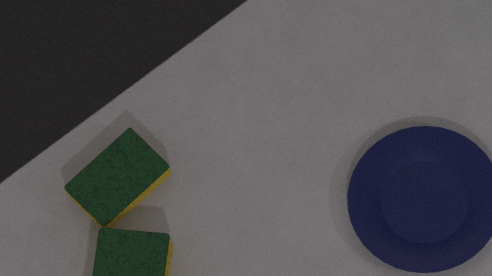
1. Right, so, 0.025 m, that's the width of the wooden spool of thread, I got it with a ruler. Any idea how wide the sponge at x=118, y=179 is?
About 0.07 m across.
